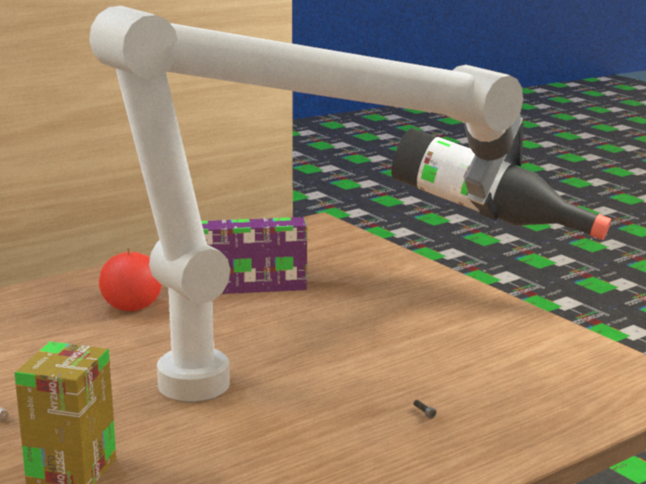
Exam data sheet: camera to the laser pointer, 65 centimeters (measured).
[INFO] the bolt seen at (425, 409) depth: 125 centimeters
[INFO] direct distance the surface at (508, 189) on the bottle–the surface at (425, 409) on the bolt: 39 centimeters
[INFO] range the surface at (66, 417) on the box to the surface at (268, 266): 53 centimeters
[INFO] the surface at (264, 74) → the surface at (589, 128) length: 424 centimeters
